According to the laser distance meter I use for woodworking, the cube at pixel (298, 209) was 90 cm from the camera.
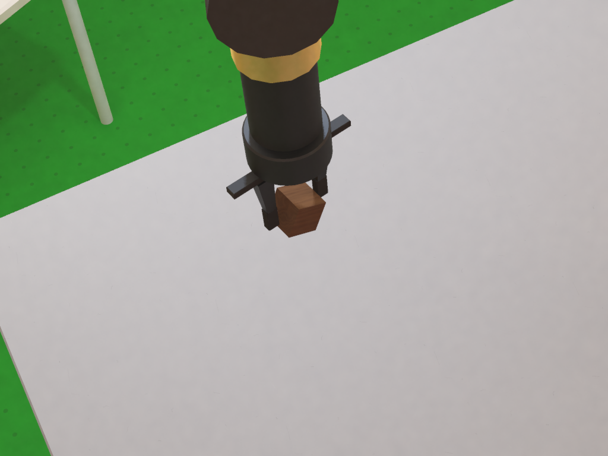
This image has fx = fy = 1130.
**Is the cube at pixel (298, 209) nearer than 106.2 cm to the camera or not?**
Yes

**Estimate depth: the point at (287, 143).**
81.8 cm

